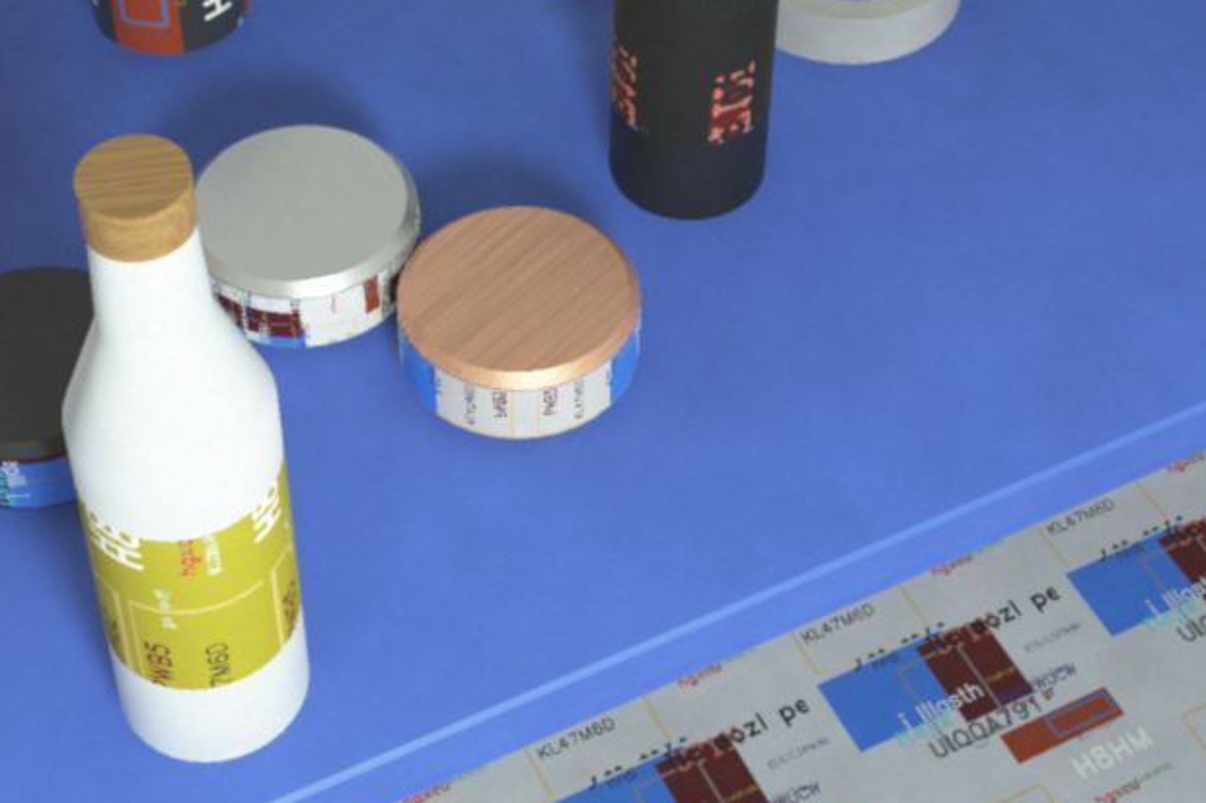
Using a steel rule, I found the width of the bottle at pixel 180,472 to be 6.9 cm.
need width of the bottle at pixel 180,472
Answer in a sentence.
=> The answer is 6.9 cm.
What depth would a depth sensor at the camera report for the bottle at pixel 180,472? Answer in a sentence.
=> The camera is 85 cm from the bottle at pixel 180,472.
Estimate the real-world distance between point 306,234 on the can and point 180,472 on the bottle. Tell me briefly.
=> Straight line: 26.1 cm.
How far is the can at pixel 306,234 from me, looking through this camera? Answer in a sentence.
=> The camera is 110.2 cm from the can at pixel 306,234.
